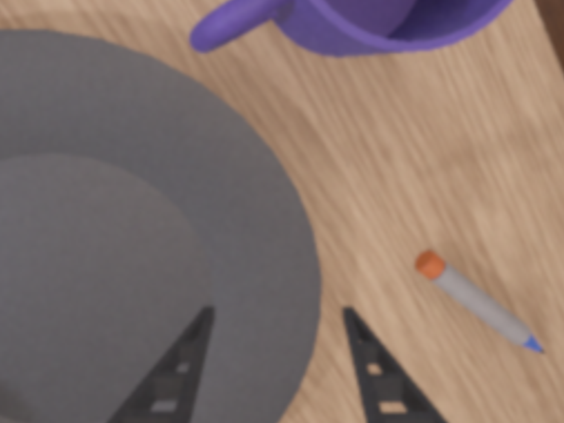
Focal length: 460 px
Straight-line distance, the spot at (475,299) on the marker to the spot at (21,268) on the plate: 23.2 cm.
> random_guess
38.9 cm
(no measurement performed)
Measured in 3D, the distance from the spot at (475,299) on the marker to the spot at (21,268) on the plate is 23.2 cm.
